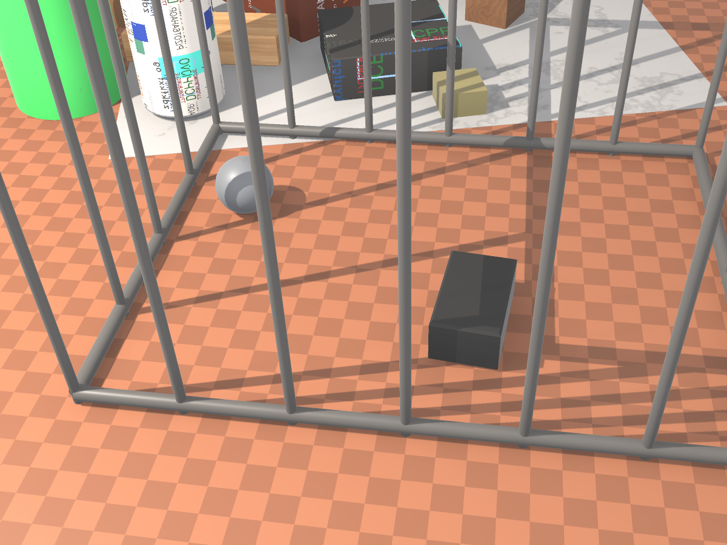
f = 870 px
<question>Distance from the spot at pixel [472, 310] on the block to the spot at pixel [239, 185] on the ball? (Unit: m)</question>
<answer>0.15 m</answer>
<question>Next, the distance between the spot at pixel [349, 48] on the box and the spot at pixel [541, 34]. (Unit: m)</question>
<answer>0.14 m</answer>
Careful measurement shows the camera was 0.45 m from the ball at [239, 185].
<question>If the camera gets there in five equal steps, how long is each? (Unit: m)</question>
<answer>0.09 m</answer>
